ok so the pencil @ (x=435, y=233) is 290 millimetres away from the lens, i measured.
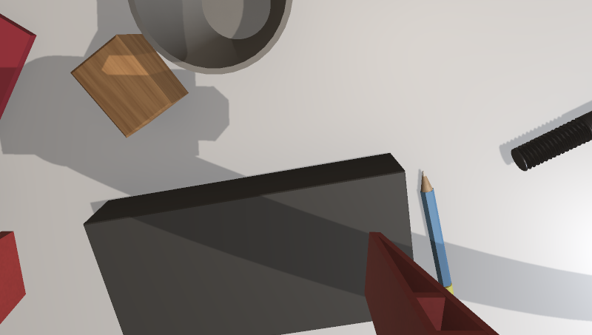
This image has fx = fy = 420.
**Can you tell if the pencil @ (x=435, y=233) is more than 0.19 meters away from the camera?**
Yes.

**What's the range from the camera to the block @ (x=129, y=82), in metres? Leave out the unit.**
0.221

